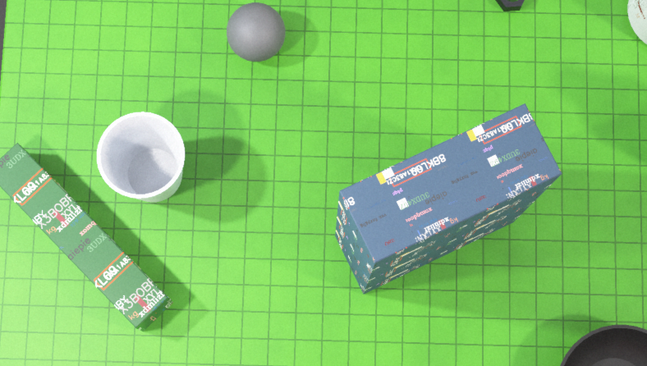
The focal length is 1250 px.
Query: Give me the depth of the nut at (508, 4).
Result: I'd estimate 1.162 m.
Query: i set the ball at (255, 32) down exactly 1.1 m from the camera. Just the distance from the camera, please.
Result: That's given as 1.1 m.
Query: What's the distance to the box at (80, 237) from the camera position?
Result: The camera is 1.072 m from the box at (80, 237).
